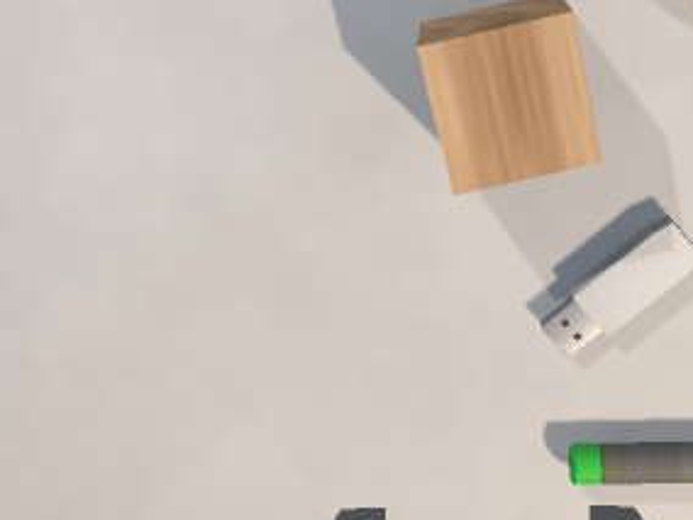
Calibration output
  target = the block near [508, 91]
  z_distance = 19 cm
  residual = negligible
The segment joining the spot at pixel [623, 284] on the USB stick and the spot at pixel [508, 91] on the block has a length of 5.5 cm.
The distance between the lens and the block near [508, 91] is 19 cm.
